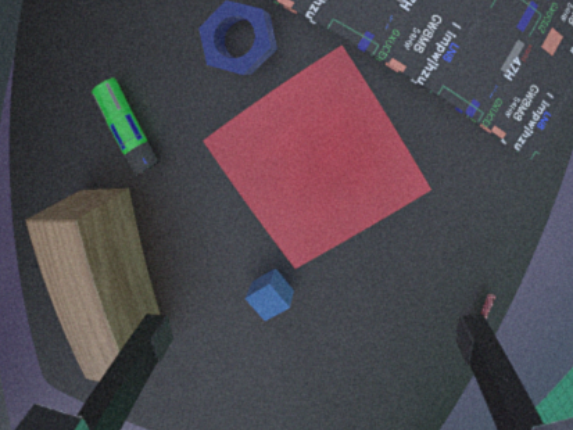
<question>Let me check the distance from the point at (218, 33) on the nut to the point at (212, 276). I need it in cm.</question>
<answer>16.7 centimetres</answer>
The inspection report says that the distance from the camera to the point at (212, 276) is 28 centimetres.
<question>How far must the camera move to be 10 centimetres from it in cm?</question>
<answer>18 centimetres</answer>
